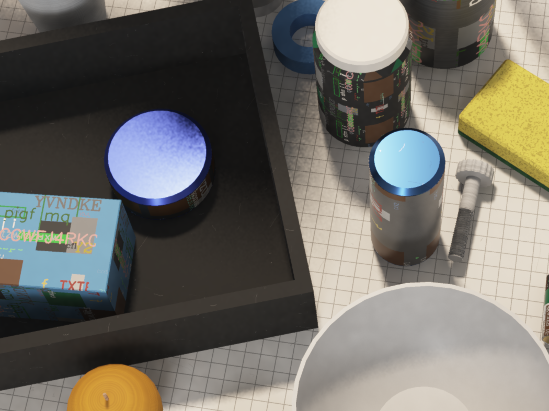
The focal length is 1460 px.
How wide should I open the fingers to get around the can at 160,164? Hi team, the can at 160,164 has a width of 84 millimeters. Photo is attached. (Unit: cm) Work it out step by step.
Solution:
Real size = 8.4 cm (your figure)
Answer: 8.4 cm
